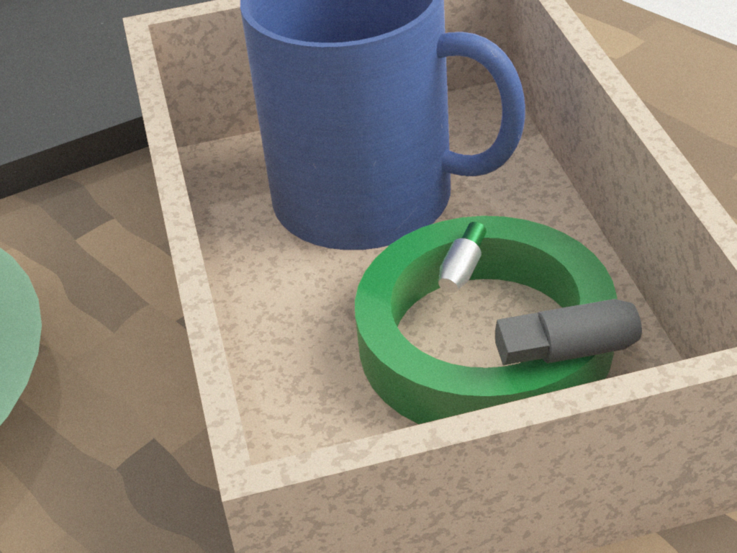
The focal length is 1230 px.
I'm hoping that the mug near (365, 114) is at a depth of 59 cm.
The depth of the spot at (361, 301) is 50 cm.
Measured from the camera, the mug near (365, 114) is 51 cm away.
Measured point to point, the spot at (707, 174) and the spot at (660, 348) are 12 cm apart.
